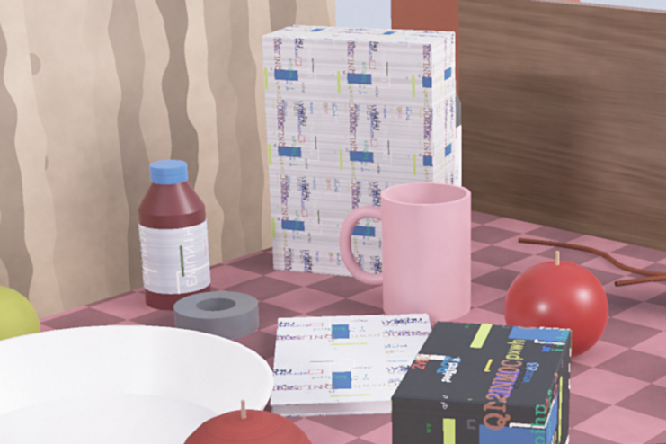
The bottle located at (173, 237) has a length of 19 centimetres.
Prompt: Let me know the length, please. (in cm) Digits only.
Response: 19

